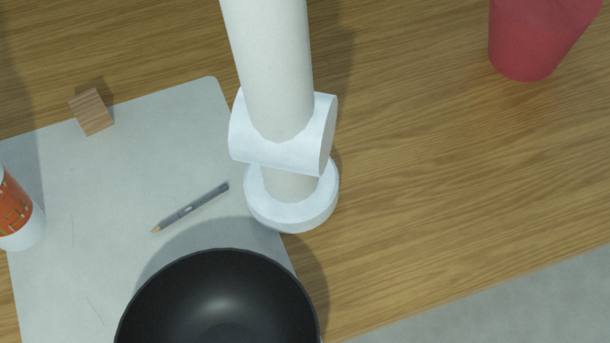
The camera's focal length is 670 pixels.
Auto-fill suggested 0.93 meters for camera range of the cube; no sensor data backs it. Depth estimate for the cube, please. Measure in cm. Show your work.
Real span ~ 5.0 cm
Endpoints: (81, 93), (100, 130)
Span in pixels = sqrt((100 - 81)**2 + (130 - 93)**2) = 42 px
Distance from the camera = focal length * real span / span in pixels = 670 * 5.0 / 42 = 79.8 cm
